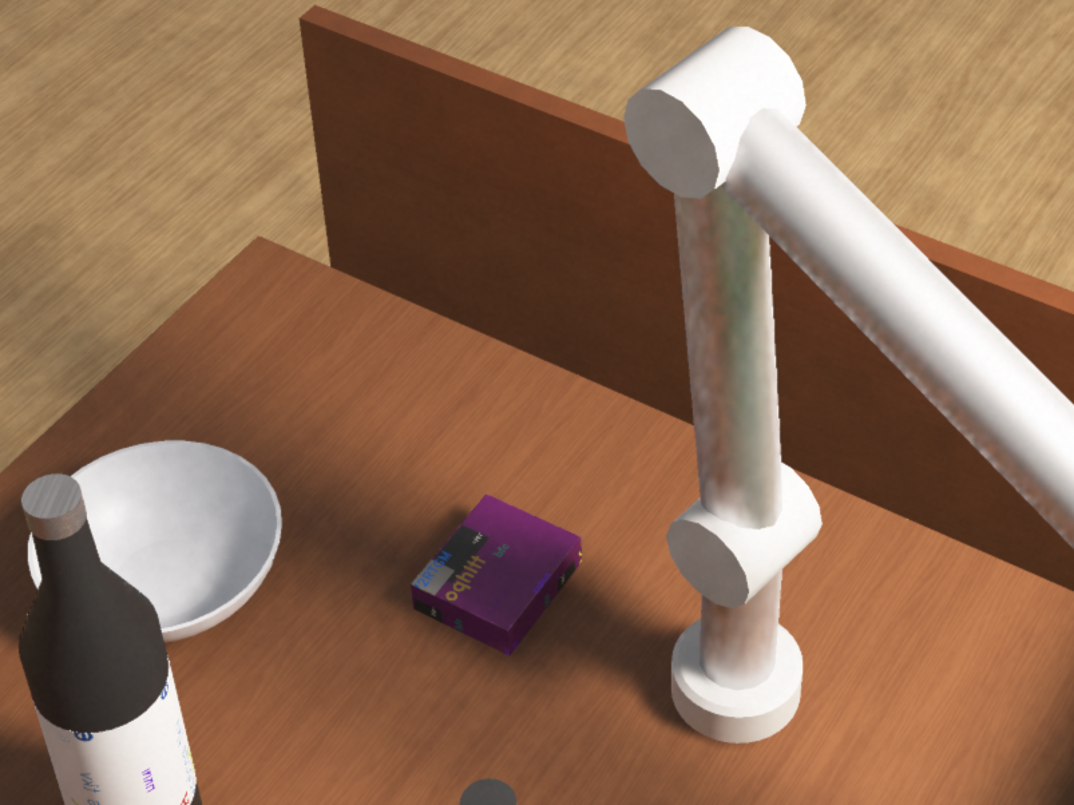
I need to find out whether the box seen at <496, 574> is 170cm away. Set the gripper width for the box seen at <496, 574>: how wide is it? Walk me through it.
Depth ≈ 141.8 cm
Endpoints: (450, 537), (544, 609)
Span in the image = √((544 − 450)² + (609 − 537)²) = 118 px
Focal length ≈ 2170 px
True span = depth × span in the image / focal length = 141.8 × 118 / 2170 = 7.7 cm
